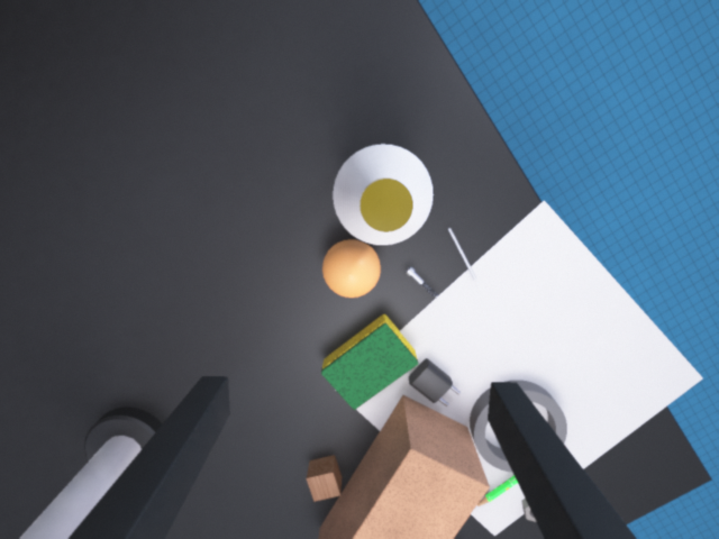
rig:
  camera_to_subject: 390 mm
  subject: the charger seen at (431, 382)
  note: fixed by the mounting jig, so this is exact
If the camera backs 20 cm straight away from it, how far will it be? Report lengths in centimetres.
59 cm
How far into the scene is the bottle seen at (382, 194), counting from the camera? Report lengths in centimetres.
Approx. 20.4 cm
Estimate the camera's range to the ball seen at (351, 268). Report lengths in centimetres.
Approx. 33.9 cm
